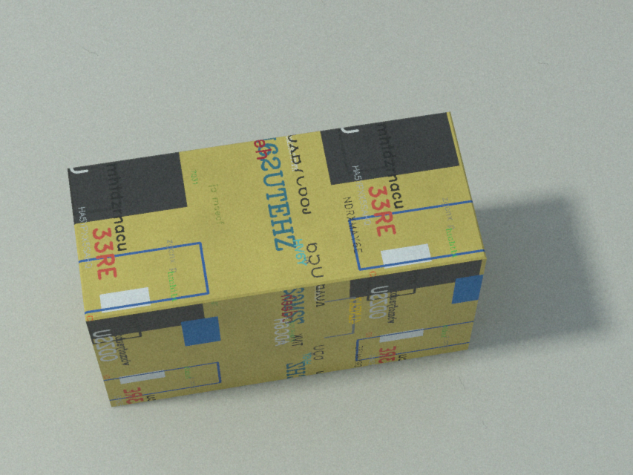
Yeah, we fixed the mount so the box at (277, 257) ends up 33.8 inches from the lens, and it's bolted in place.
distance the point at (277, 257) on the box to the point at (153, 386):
5 inches
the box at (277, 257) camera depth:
33.8 inches
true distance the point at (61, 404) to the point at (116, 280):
5.2 inches
